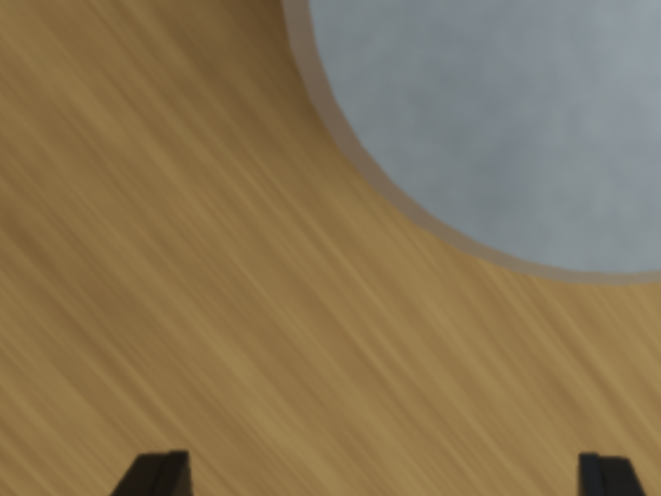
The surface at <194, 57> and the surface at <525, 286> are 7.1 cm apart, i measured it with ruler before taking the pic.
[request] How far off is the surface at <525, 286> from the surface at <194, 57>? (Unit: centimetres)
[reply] 7.1
